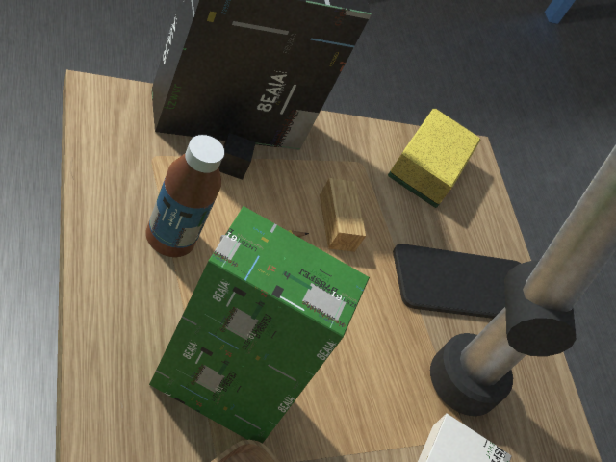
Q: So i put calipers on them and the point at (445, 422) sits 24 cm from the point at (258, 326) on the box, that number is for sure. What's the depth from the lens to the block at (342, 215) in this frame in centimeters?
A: 88.6 cm
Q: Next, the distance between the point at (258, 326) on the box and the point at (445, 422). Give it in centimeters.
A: 24 cm
